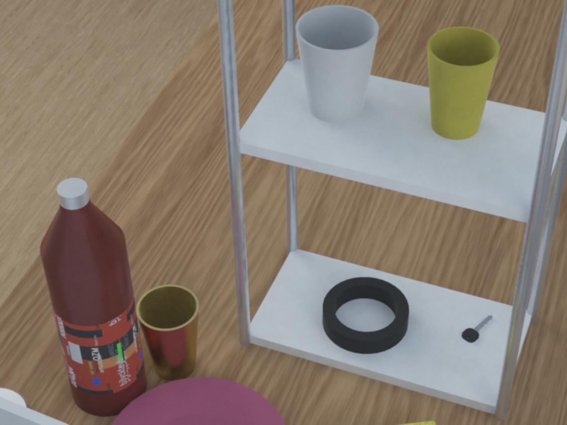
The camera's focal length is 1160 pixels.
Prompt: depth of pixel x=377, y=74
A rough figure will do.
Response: 6 ft

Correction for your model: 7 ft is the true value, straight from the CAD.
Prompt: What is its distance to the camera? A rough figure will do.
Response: 7 ft

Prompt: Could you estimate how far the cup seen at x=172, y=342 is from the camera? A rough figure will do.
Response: 5 ft

